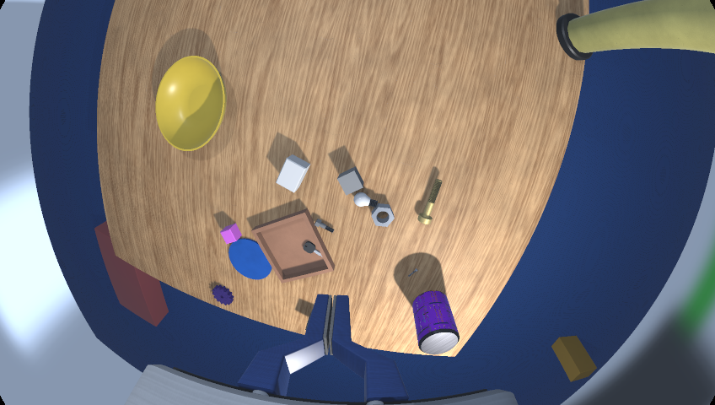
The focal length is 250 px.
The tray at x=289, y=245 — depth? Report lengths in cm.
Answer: about 44.1 cm
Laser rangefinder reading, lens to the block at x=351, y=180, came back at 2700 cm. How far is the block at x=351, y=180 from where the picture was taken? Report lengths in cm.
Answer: That 2700 cm doesn't fit this picture. I'd estimate 36.6 cm.
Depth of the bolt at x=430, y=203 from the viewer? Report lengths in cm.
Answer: about 38.3 cm
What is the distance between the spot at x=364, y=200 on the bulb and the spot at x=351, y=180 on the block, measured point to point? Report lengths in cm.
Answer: about 3.9 cm
